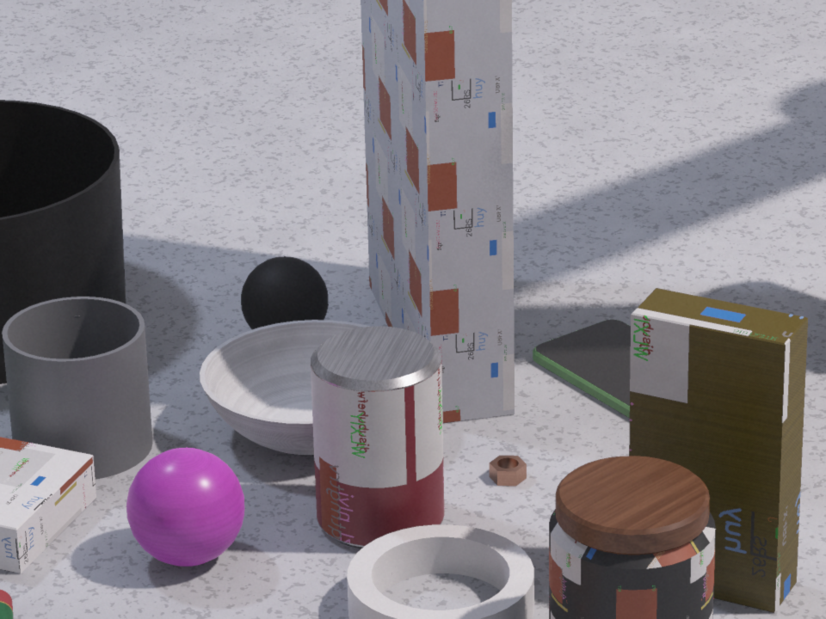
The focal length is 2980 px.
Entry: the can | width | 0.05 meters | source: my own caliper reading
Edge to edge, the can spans 0.05 meters.
